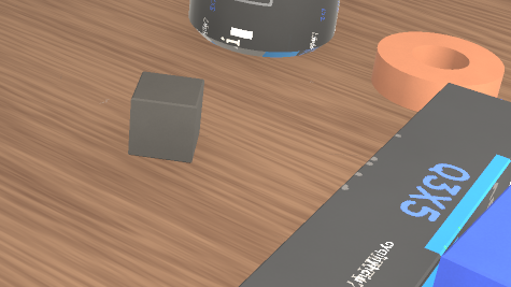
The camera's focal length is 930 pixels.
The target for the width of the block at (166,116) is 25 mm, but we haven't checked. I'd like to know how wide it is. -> 31 mm
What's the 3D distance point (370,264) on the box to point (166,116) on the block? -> 144 mm
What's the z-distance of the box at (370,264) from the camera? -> 306 mm
